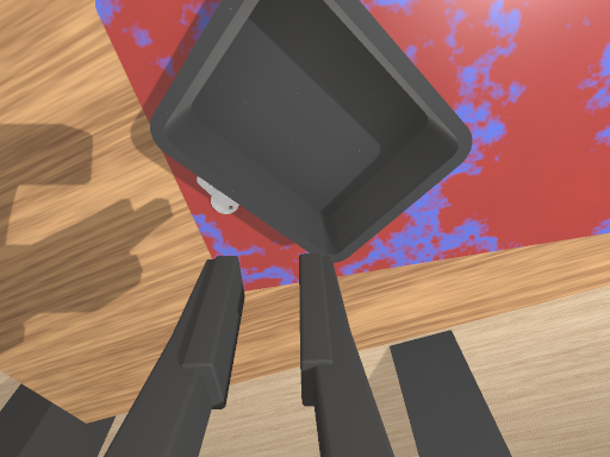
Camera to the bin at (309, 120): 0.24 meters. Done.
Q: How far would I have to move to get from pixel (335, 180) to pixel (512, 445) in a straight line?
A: 2.52 meters.
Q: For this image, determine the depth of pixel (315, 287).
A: 0.085 meters.
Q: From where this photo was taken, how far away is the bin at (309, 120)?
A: 0.24 meters.
